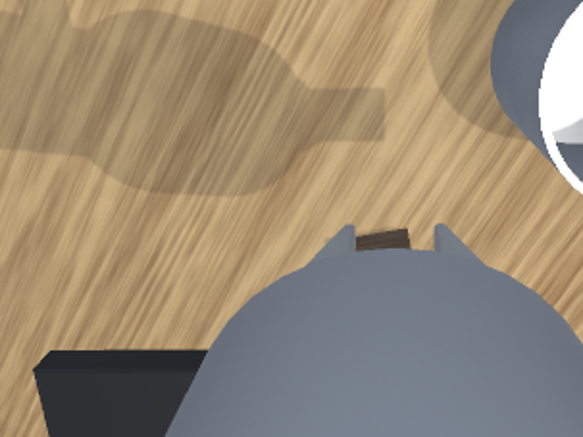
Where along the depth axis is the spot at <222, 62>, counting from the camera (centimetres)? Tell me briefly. Seen from the camera, the spot at <222, 62> lies at a depth of 25.3 cm.
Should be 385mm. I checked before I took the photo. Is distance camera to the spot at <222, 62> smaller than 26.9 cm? No.
